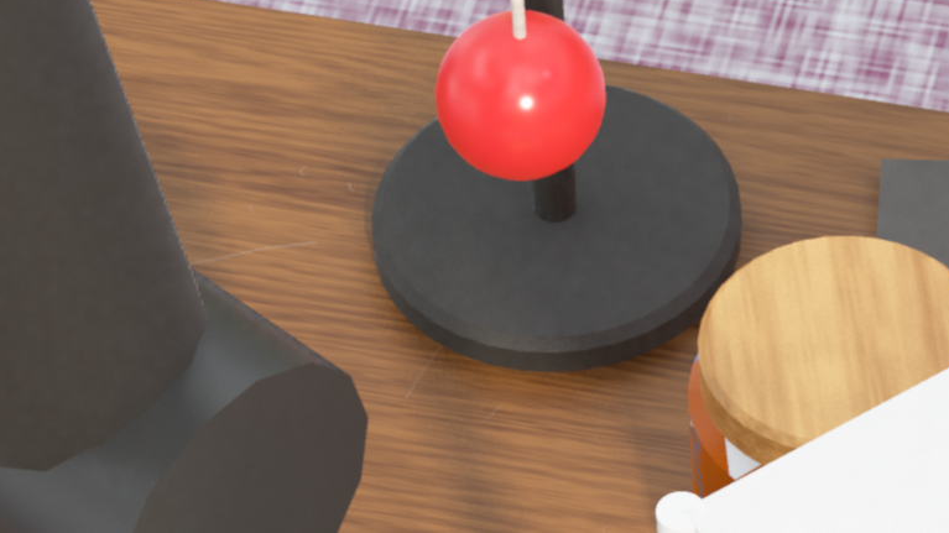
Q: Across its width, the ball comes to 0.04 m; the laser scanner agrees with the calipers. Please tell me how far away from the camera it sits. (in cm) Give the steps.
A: True size = 4.0 cm (from the question)
Edges: (460, 35), (580, 155)
Size in pixels = sqrt((580 - 460)^2 + (155 - 35)^2) = 170 px
Focal length ≈ 6210 px
Distance = focal length * true size / size in pixels = 6210 * 4.0 / 170 = 146.1 cm
